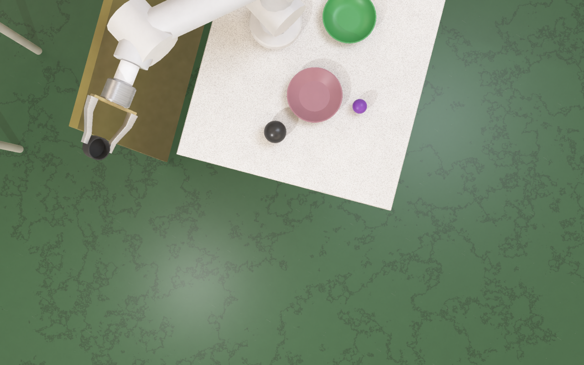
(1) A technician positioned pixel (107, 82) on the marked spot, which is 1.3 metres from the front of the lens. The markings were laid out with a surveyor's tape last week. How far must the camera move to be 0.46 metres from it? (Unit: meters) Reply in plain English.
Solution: That would be 0.84 metres.
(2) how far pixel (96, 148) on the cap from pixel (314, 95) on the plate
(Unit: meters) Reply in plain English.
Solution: Straight line: 0.49 metres.
